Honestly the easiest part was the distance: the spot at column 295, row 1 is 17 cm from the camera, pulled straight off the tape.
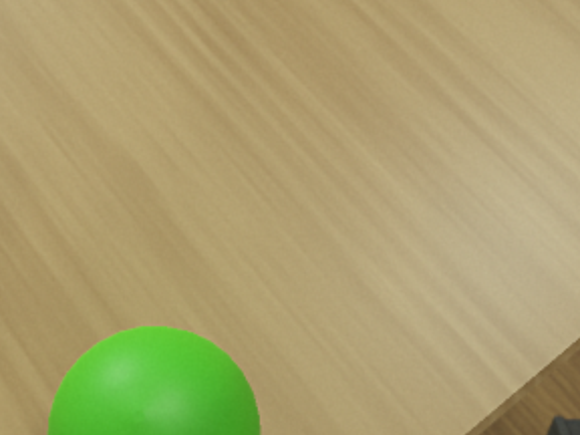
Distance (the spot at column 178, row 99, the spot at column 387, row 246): 5 cm
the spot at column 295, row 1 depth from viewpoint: 17 cm
